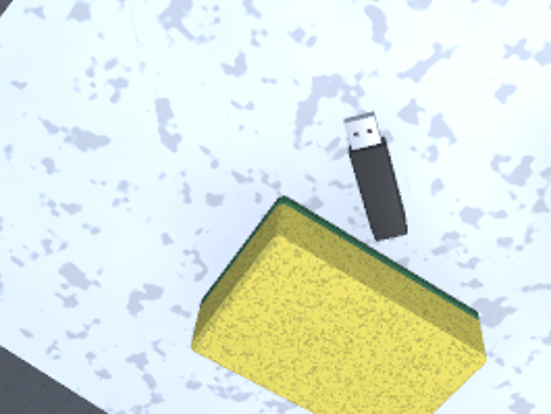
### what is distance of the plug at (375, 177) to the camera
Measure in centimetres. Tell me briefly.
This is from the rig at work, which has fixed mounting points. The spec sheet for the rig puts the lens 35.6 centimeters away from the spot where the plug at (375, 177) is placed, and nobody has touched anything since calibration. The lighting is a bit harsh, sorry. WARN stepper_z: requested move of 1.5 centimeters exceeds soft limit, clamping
35.6 centimetres from the camera.

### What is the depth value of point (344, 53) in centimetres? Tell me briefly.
34.2 centimetres.

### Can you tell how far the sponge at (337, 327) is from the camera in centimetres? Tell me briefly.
The camera is 36.4 centimetres from the sponge at (337, 327).

